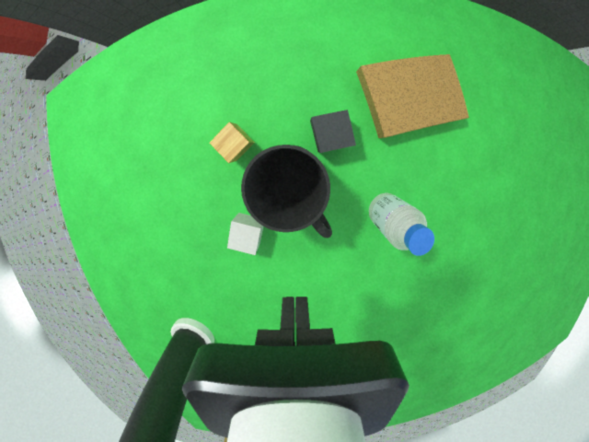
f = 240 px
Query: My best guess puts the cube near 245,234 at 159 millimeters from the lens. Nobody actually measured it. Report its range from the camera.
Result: approx. 296 millimeters
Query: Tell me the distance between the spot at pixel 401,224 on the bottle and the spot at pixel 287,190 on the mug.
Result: approx. 153 millimeters
